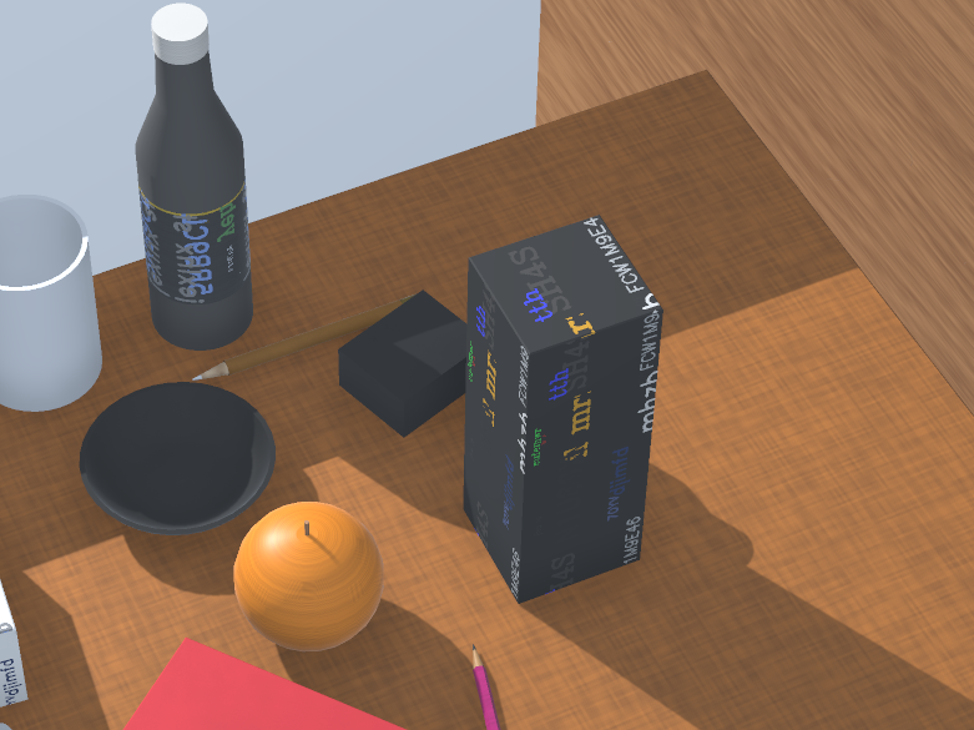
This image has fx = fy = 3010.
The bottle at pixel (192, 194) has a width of 0.06 m.
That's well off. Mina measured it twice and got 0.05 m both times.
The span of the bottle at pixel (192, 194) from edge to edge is 0.05 m.
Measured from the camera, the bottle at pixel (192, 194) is 1.42 m away.
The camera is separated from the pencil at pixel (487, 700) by 1.36 m.
